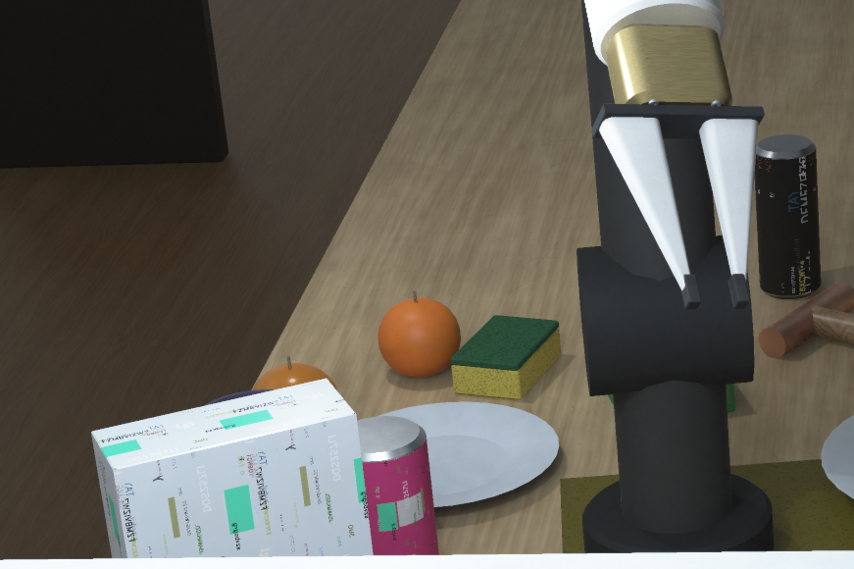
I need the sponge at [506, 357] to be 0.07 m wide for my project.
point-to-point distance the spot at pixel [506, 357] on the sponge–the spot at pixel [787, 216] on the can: 0.29 m.
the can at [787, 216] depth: 2.22 m.
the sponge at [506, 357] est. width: 0.08 m.
